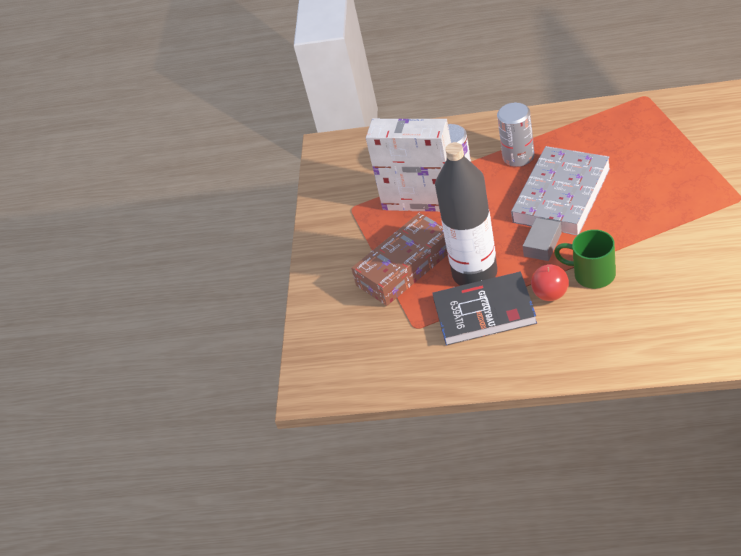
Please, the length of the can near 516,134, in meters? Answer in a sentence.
Along its longest axis, the can near 516,134 measures 0.13 meters.

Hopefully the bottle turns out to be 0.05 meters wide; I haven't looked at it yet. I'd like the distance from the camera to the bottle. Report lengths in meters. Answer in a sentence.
The distance from the camera to the bottle is 2.05 meters.

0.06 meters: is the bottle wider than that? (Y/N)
Y

